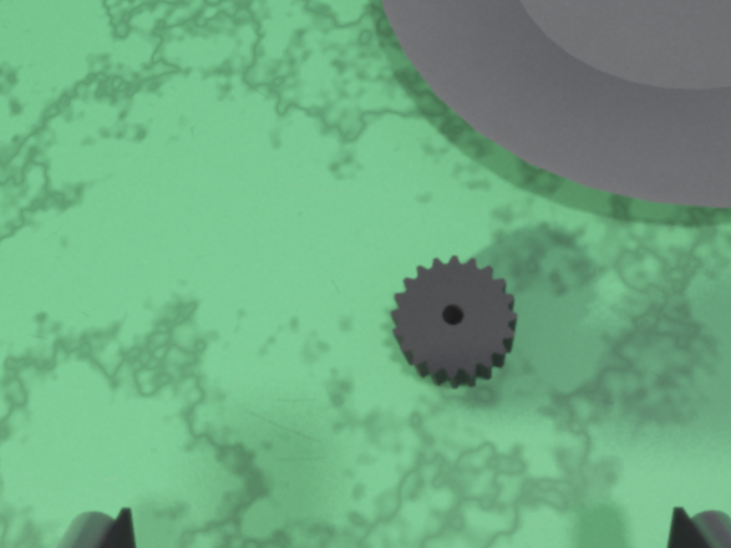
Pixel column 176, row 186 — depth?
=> 8.8 inches
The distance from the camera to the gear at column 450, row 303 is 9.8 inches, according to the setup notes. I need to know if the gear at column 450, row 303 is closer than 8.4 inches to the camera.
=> no
